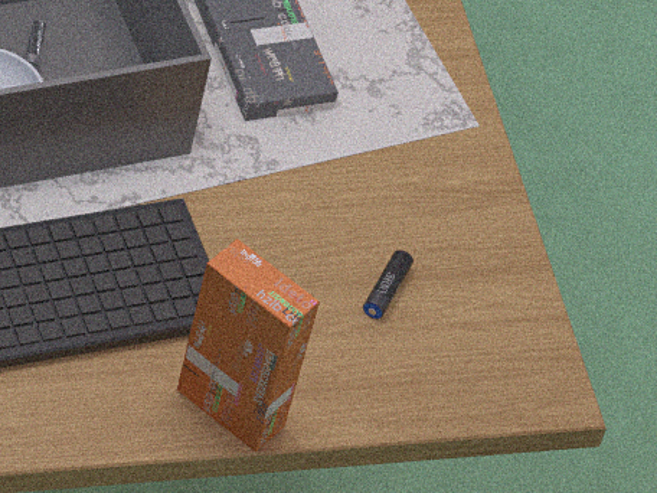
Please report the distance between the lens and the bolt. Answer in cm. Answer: 290 centimeters.
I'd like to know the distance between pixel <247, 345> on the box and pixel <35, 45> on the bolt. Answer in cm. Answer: 42 centimeters.
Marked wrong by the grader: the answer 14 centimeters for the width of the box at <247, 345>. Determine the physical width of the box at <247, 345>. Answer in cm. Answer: 9 centimeters.
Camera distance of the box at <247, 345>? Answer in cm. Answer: 259 centimeters.
